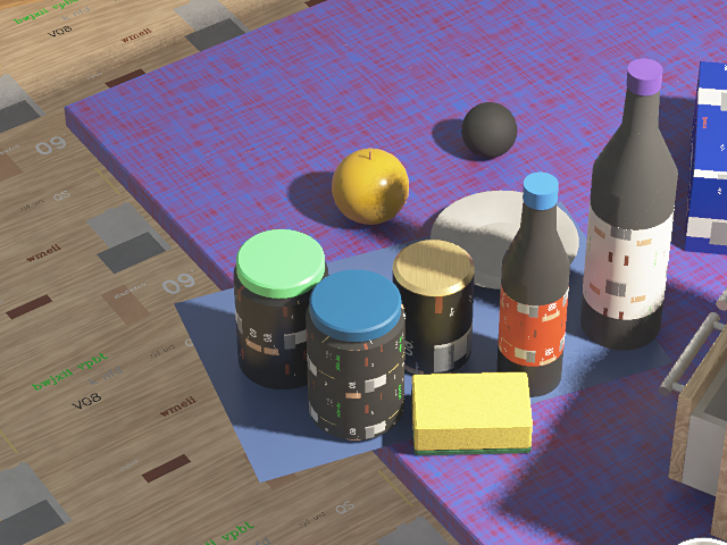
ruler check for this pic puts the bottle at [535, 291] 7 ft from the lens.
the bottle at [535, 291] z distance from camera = 7 ft
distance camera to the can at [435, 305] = 7 ft
